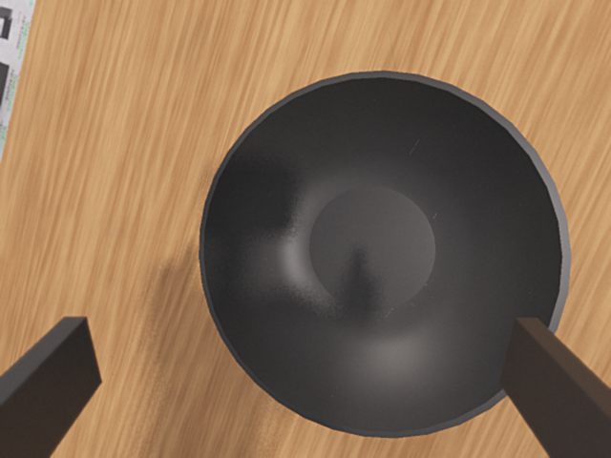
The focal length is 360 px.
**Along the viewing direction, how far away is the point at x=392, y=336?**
around 20 cm

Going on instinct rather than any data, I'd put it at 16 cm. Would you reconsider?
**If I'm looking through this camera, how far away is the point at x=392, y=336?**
around 20 cm

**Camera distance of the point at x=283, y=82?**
around 22 cm

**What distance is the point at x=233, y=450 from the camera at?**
around 24 cm

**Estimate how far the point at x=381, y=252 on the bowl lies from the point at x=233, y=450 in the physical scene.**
around 17 cm

